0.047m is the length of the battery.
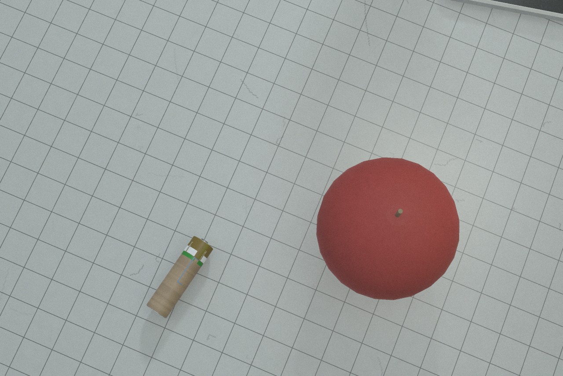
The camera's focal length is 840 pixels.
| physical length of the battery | 0.047m |
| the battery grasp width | 0.013m |
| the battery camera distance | 0.46m |
